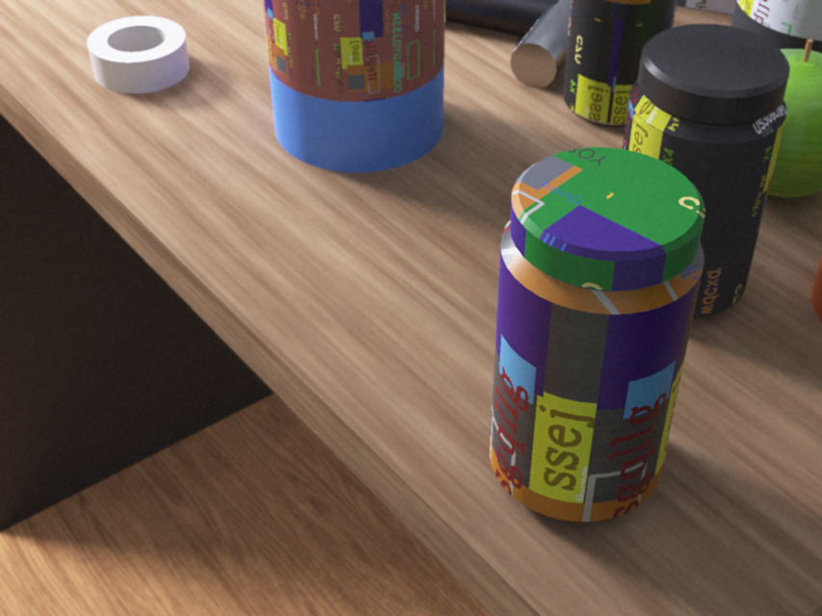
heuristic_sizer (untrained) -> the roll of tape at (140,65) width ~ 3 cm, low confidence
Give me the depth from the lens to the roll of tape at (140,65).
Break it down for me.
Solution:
Actual size ≈ 5.0 cm
Edge pixels: (92, 62), (186, 47)
Apparent size = √((186 − 92)² + (62 − 47)²) = 95 px
Focal length ≈ 1170 px
Depth = focal length × actual size / apparent size = 1170 × 5.0 / 95 = 61.6 cm
